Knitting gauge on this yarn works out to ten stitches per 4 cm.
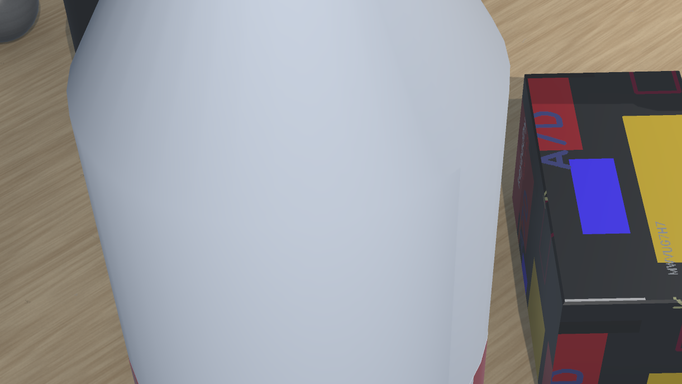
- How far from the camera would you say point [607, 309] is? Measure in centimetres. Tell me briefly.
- The depth of point [607, 309] is 41 cm.
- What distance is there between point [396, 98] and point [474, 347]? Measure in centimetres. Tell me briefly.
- The Euclidean distance from point [396, 98] to point [474, 347] measures 8.4 cm.
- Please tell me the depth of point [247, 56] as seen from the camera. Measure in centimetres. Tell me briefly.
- The camera sees point [247, 56] at a depth of 20.7 cm.
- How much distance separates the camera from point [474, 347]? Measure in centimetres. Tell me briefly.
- Relative to the camera, point [474, 347] sits at a depth of 27.8 cm.
